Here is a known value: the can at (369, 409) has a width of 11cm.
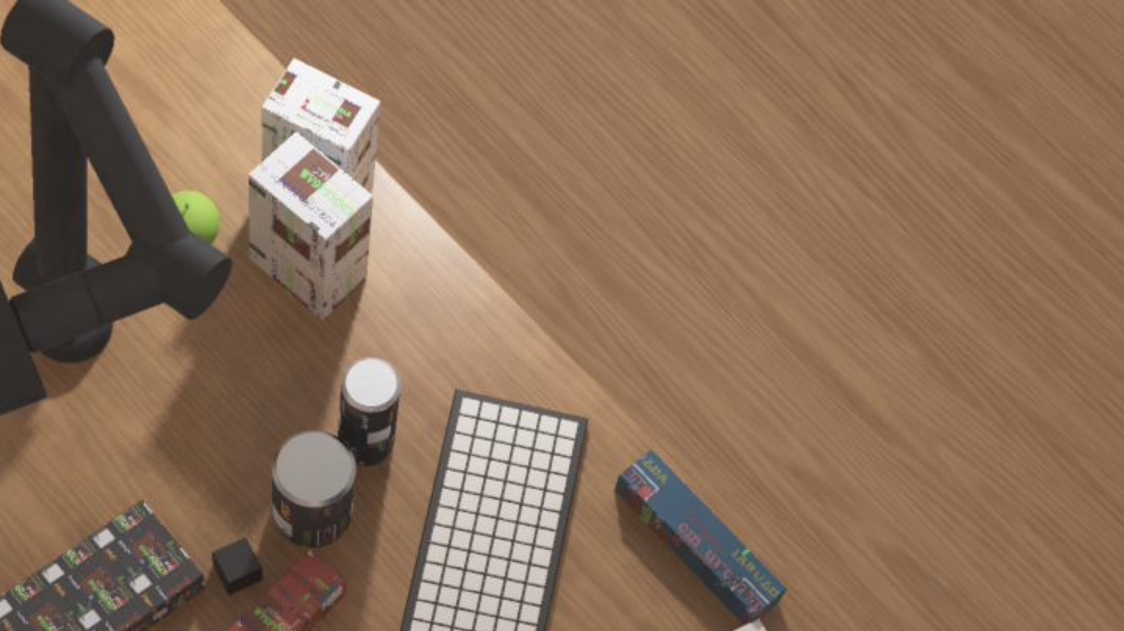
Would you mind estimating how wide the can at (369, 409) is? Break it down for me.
Actual size = 11.0 cm (given)
No estimate is needed, so the answer is 11.0 cm.
